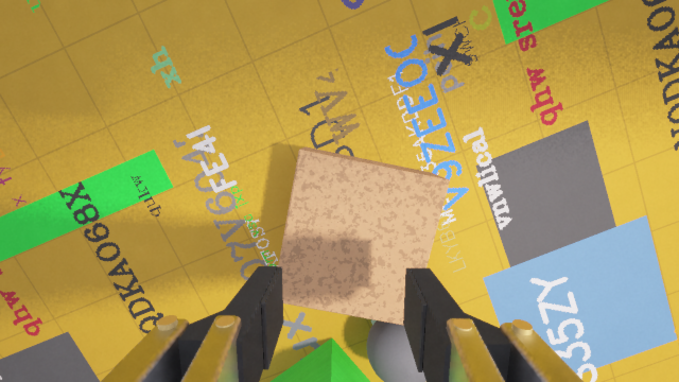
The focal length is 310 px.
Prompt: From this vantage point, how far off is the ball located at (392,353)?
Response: Approx. 6.3 inches

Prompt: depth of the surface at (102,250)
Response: Approx. 7.4 inches

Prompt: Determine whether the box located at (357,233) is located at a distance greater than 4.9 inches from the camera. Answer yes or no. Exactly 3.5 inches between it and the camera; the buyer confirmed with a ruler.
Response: No

